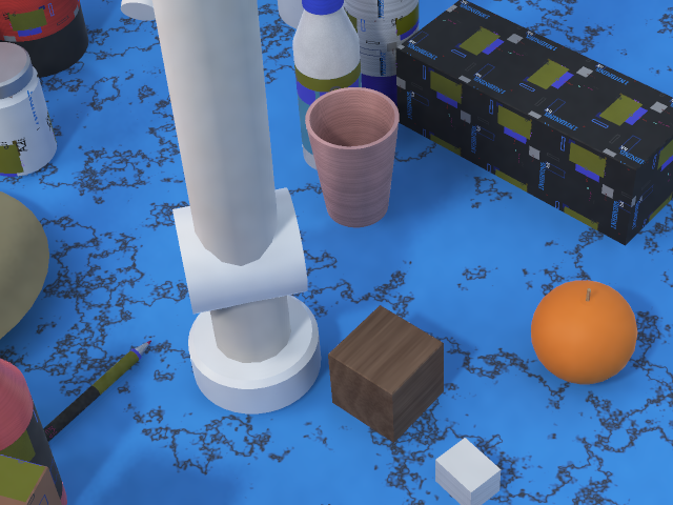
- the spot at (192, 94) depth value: 685 mm
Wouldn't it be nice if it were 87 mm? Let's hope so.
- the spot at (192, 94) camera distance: 685 mm
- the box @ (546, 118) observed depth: 970 mm
